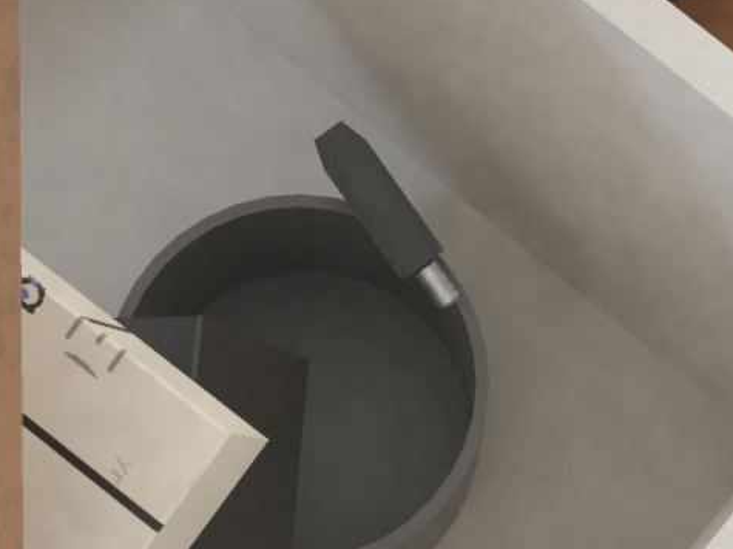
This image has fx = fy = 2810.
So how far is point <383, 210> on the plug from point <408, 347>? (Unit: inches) That's roughly 3.5 inches.
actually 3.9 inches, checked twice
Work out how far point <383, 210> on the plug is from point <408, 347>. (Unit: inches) Straight line: 3.9 inches.
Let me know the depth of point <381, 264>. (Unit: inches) 30.5 inches from the camera.
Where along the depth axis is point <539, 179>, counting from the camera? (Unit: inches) That's 28.8 inches.
